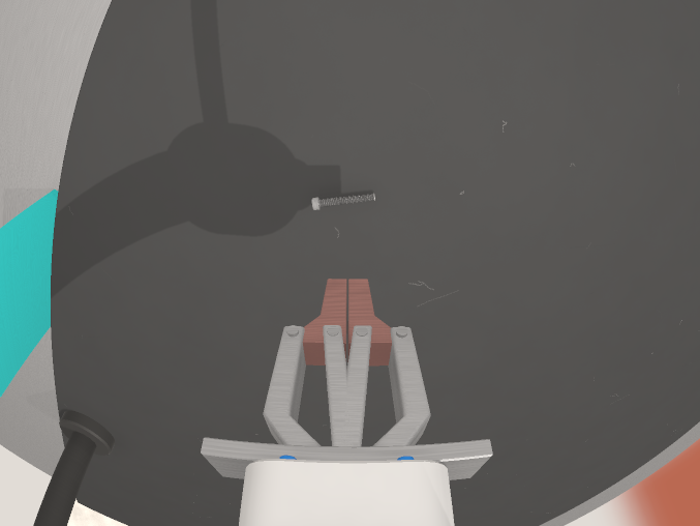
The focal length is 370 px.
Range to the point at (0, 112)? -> ~808 mm
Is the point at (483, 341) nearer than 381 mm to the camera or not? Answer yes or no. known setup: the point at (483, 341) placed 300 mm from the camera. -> Yes
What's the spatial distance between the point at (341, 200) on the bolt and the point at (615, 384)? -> ~395 mm
